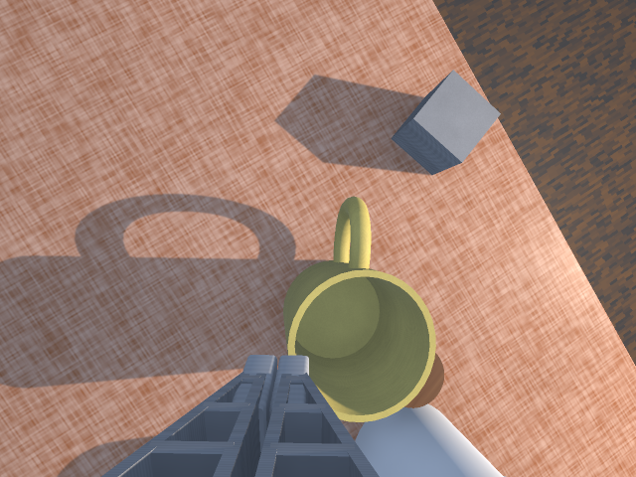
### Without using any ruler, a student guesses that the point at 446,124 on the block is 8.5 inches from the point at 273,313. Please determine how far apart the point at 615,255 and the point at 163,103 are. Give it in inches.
About 61.9 inches

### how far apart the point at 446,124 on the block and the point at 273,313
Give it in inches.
About 6.2 inches

